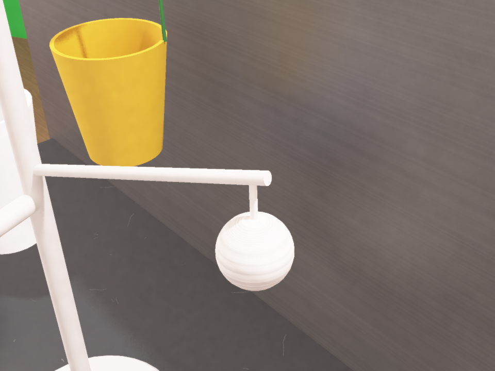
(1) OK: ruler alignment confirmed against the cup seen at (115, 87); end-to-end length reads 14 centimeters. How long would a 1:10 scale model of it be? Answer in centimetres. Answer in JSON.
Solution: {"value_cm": 1.4}
